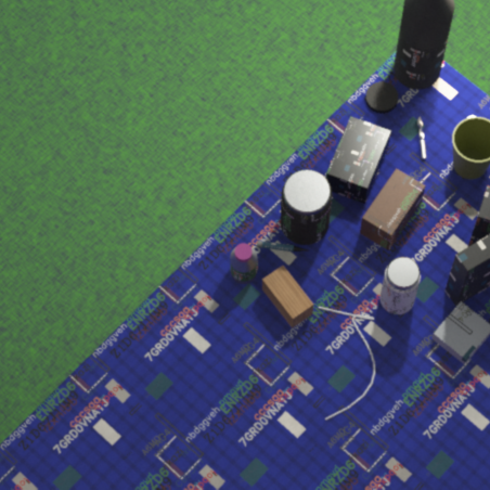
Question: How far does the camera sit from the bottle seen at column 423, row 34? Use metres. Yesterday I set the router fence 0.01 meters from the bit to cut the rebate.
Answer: 2.86 meters

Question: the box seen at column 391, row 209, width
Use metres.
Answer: 0.07 meters

